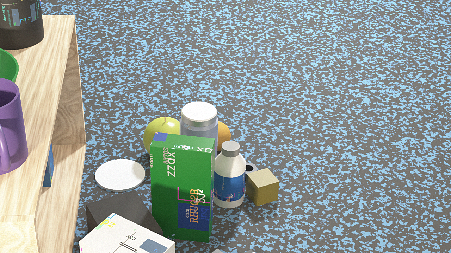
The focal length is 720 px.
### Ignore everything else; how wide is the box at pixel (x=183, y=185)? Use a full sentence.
The true width of the box at pixel (x=183, y=185) is 96 mm.

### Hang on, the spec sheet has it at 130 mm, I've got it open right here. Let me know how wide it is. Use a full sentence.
The true width of the box at pixel (x=183, y=185) is 130 mm.

